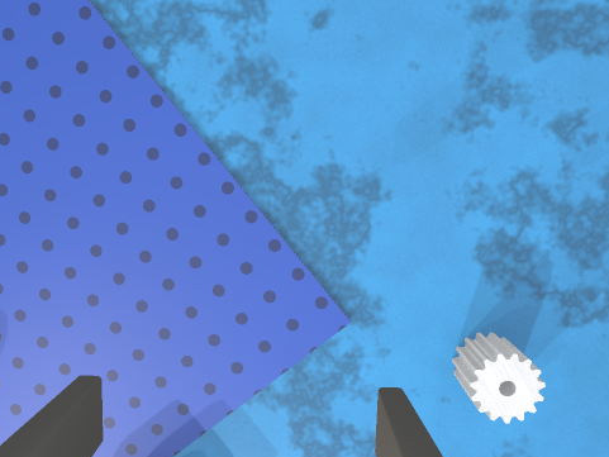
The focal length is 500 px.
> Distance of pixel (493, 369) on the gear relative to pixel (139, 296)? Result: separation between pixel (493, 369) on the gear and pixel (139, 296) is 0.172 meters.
0.172 meters.
